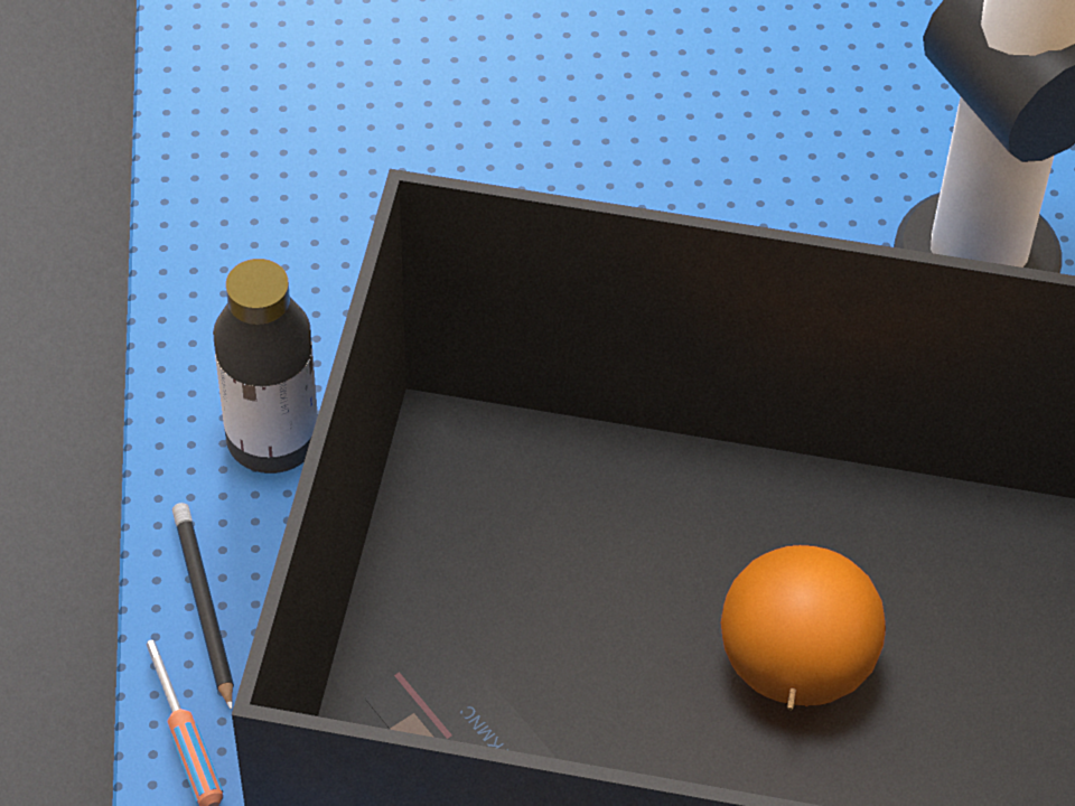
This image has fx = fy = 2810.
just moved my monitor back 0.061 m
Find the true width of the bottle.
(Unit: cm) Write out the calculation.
Distance from the camera ≈ 137.0 cm
Edges: (218, 369), (313, 362)
Apparent size = √((313 − 218)² + (369 − 362)²) = 95 px
Physical size = distance from the camera × apparent size ÷ focal length = 137.0 × 95 ÷ 2810 = 4.6 cm
